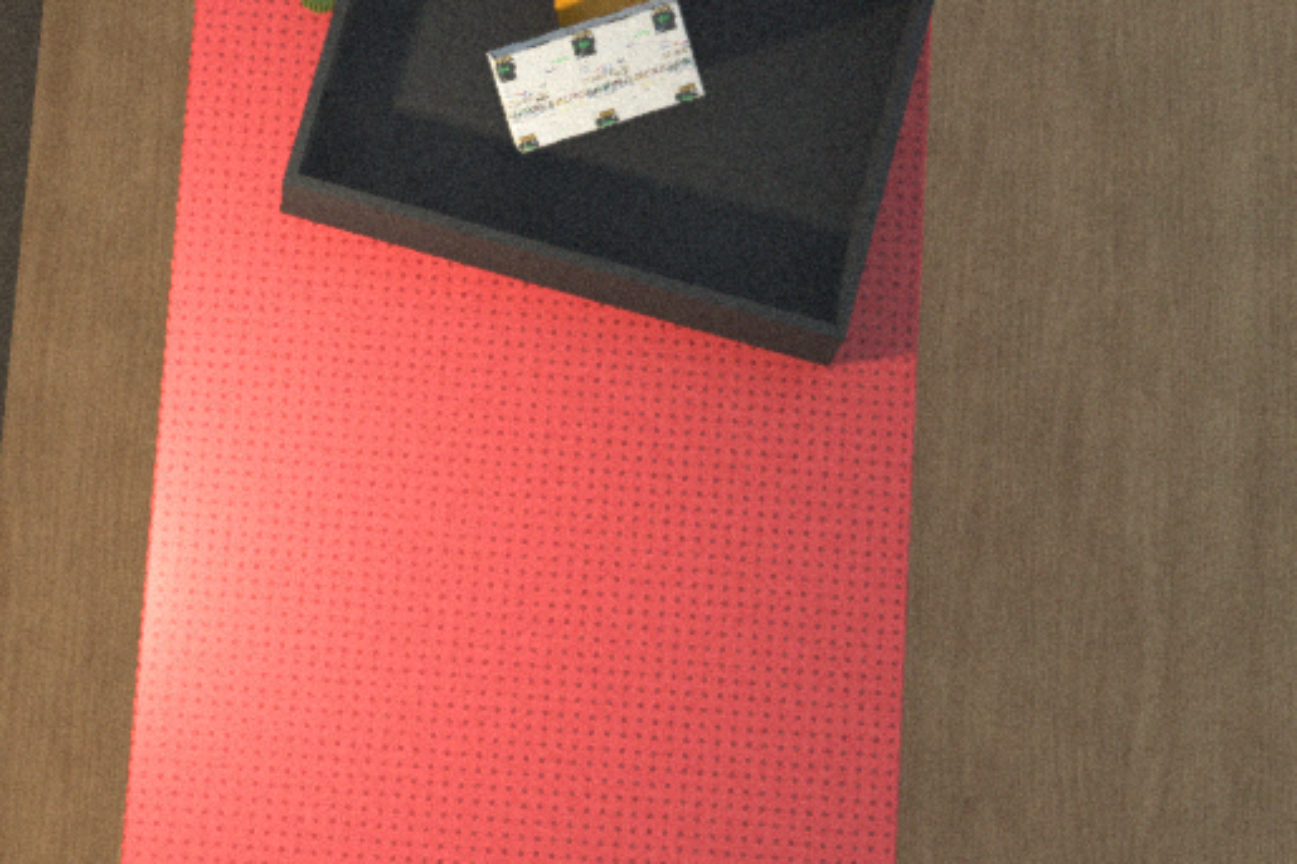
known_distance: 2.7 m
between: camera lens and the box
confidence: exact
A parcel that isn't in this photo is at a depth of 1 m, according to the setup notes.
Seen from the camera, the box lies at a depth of 2.7 m.
